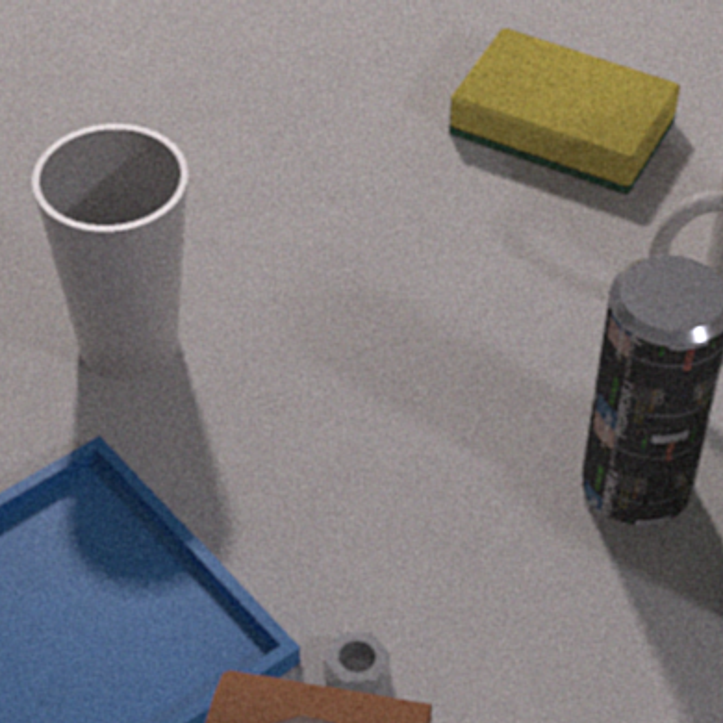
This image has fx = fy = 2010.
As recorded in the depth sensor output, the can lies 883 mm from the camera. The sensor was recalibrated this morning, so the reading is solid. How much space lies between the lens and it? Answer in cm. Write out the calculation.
Depth = 88.3 cm (as stated)
So the depth is 88.3 cm.
